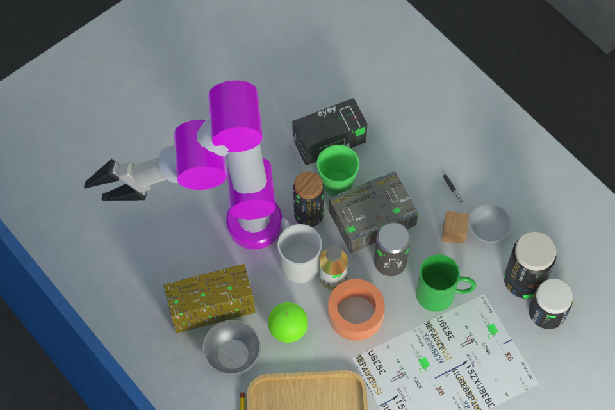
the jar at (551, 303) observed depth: 2.36 meters
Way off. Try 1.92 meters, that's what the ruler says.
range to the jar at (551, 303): 1.92 meters
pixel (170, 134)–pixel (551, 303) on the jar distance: 0.71 meters
